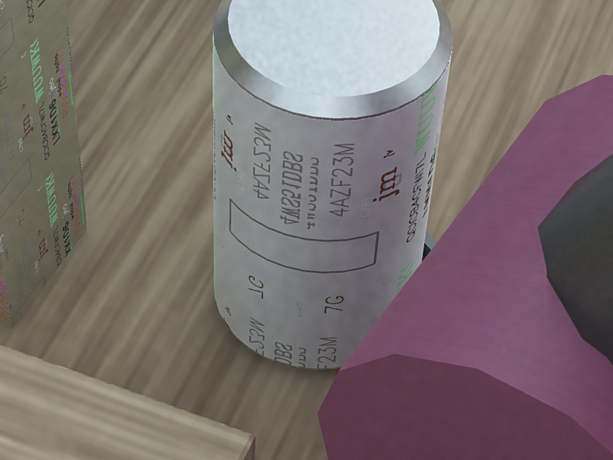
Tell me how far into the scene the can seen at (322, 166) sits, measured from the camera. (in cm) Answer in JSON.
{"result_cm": 45.9}

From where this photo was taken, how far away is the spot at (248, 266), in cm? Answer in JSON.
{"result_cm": 50.5}

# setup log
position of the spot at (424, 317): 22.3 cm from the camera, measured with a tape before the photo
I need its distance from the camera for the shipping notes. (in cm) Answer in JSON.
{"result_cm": 22.3}

